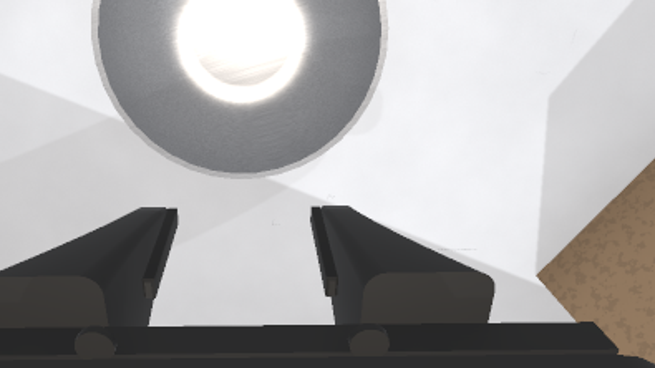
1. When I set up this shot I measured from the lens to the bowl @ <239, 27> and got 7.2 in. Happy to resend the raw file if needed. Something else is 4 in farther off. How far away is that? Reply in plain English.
It works out to 11.2 in.
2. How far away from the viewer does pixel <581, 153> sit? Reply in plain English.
The depth is 9.2 in.
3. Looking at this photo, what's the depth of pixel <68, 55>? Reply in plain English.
Depth: 7.1 in.
